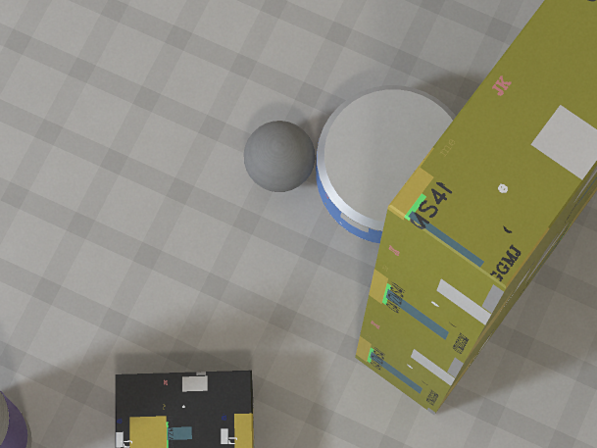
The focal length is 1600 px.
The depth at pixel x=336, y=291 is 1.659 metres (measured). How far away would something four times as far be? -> 6.636 metres
